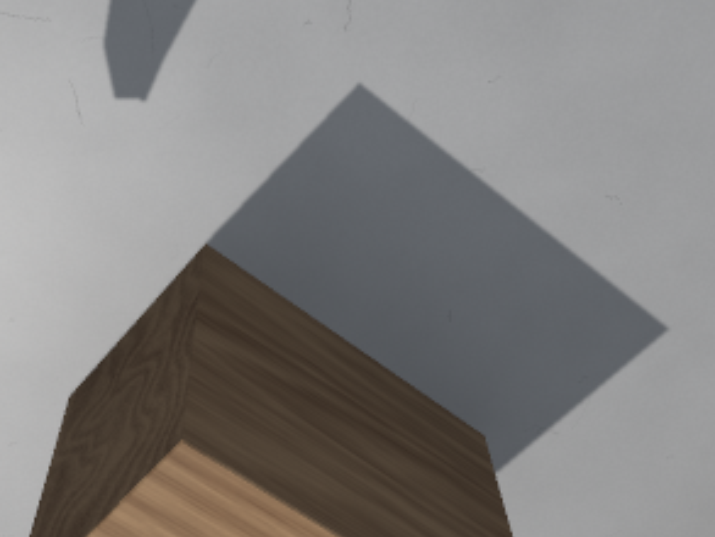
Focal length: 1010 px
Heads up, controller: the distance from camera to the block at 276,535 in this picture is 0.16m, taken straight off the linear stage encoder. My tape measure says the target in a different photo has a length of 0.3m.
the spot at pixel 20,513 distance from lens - 0.234m
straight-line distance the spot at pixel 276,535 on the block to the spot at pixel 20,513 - 0.101m
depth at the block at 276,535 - 0.16m
